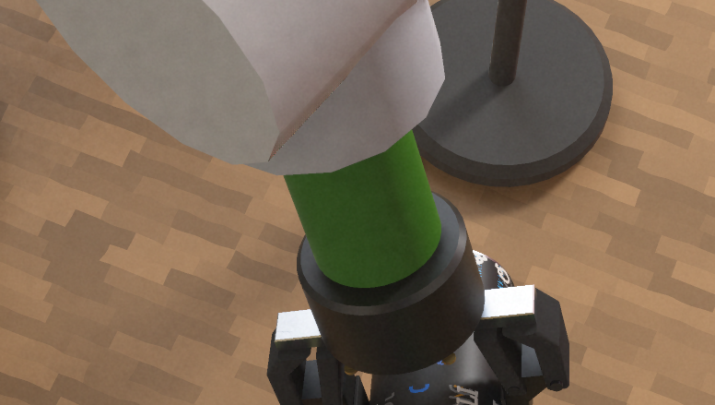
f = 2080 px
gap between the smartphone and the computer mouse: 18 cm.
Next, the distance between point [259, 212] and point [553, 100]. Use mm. Approximately 154 mm
